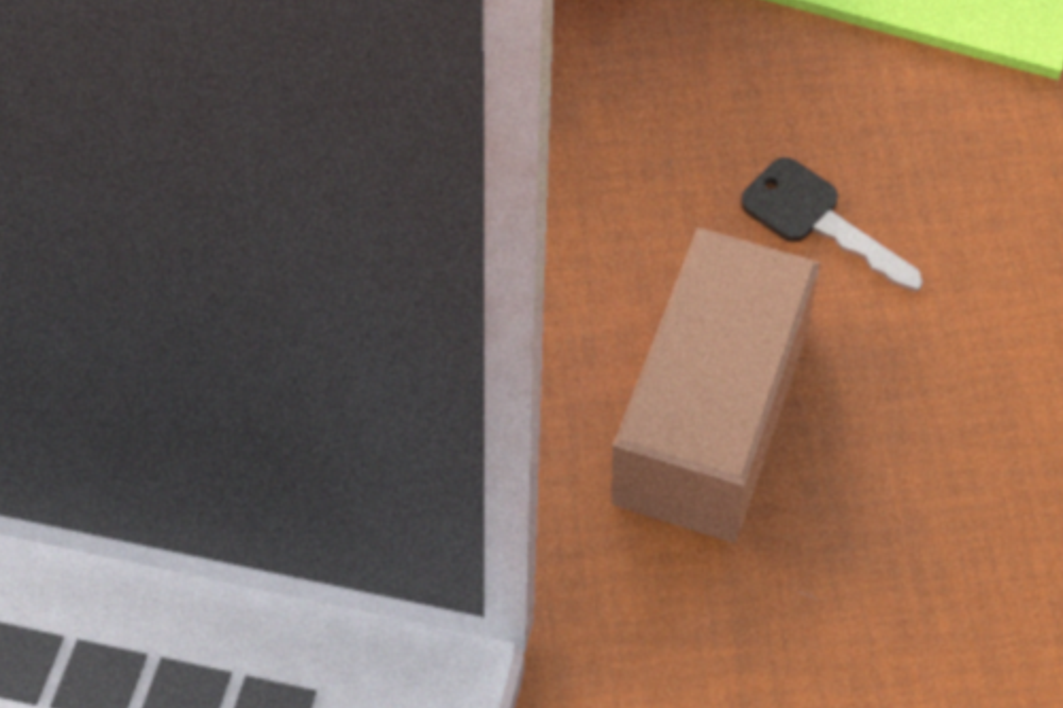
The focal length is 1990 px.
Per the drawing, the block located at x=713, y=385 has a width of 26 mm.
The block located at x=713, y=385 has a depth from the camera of 363 mm.
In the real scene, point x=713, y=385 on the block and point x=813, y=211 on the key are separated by 64 mm, point to point.
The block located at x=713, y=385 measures 26 mm across.
